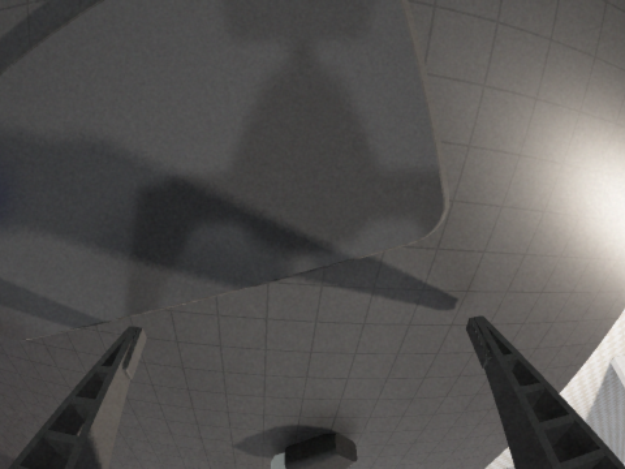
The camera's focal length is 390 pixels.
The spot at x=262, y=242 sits 8.4 cm from the camera.
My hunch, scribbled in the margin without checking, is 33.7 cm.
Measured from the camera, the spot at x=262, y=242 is 8.4 cm away.
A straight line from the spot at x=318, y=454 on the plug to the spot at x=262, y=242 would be 10.7 cm long.
